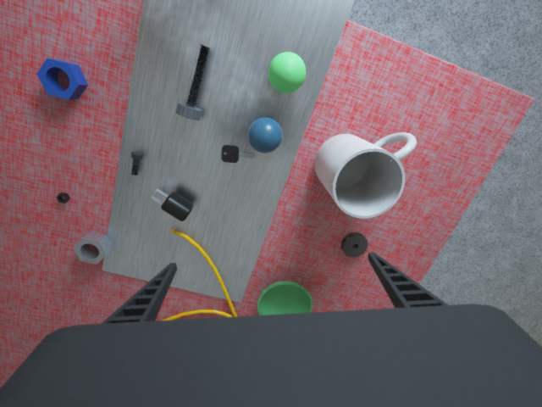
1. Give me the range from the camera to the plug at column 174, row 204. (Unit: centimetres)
Close to 37 cm.
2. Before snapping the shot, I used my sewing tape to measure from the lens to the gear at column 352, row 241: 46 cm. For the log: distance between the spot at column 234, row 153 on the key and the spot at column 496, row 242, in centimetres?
I get 179 cm.
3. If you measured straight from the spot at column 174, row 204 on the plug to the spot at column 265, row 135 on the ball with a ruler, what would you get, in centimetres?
16 cm
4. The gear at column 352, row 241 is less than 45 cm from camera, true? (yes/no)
No
